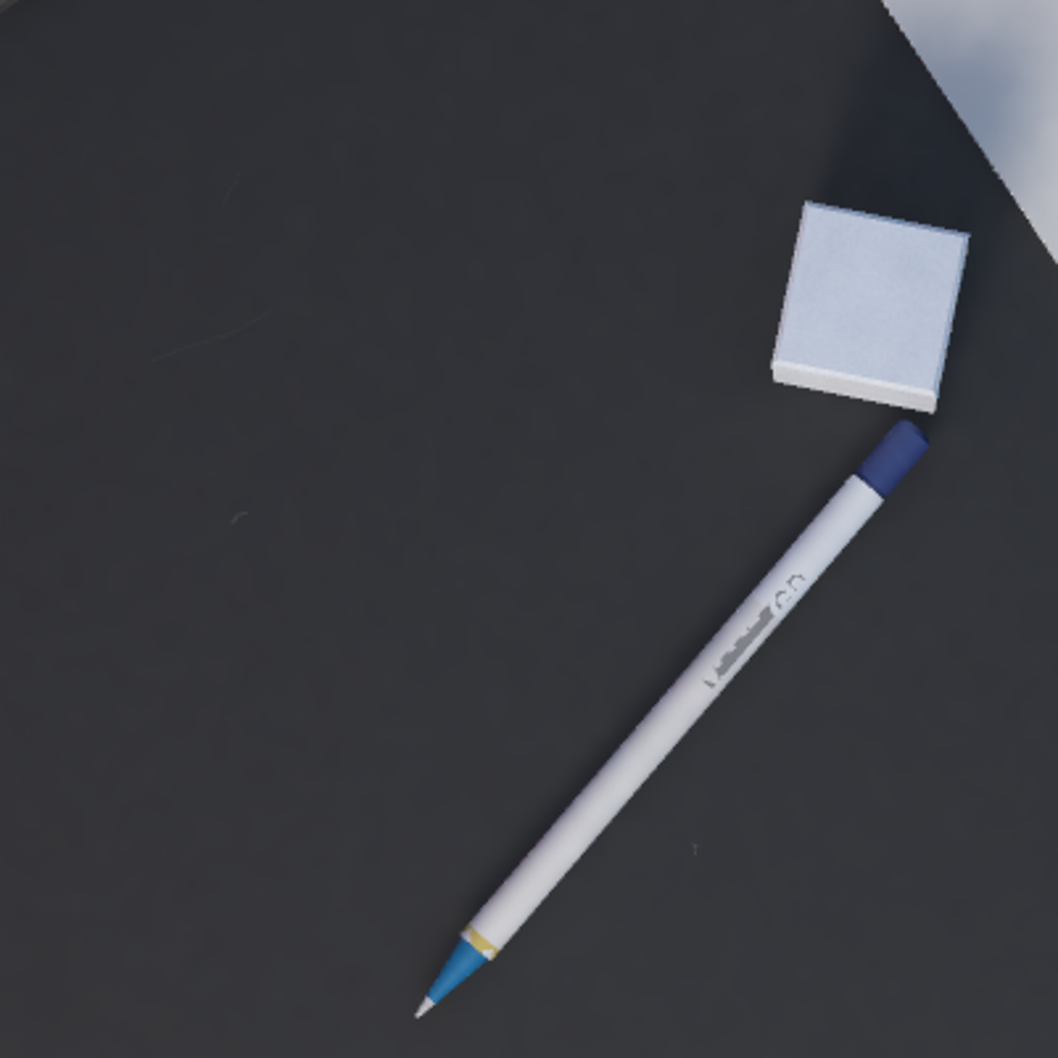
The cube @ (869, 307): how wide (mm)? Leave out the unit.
29
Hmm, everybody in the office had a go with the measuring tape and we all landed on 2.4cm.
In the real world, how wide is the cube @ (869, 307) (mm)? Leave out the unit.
24
